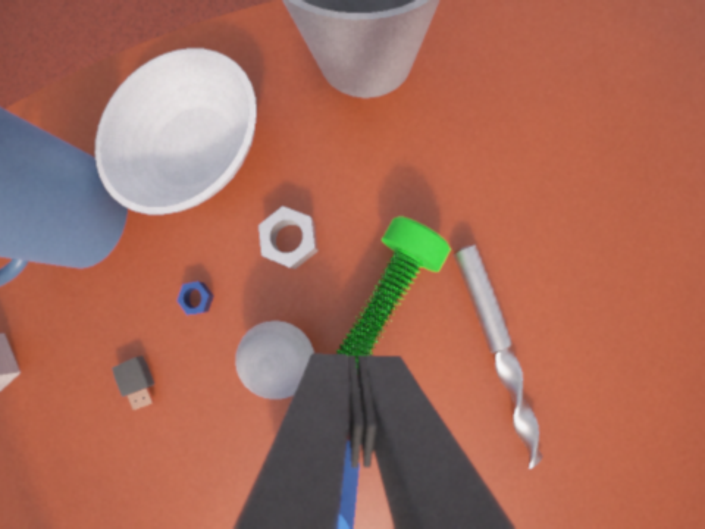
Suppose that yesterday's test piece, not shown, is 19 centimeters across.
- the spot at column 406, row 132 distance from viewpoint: 21.2 centimeters.
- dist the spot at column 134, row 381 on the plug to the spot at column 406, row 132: 19.9 centimeters.
